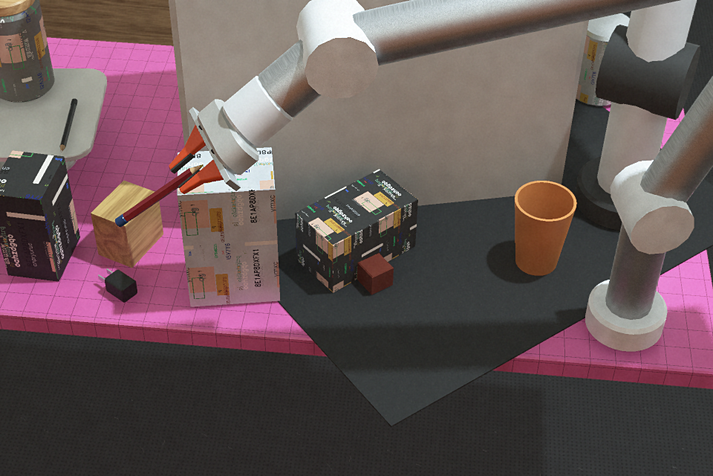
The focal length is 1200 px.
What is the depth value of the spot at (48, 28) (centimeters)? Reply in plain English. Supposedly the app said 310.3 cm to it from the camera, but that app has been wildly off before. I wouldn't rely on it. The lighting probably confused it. I'd estimate 268.2 cm.
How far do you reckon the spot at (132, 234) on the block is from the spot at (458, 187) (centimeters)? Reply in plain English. Estimated: 39.4 cm.
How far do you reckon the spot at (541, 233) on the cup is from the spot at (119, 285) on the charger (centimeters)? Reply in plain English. I get 47.1 cm.
